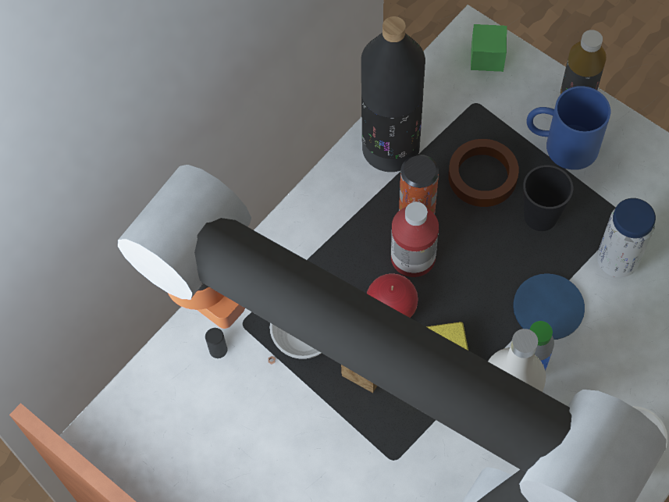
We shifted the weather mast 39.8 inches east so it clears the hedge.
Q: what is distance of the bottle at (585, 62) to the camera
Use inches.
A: about 74.2 inches
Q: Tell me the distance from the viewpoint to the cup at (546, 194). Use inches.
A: about 74.3 inches
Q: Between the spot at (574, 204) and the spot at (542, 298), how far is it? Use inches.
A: about 6.5 inches
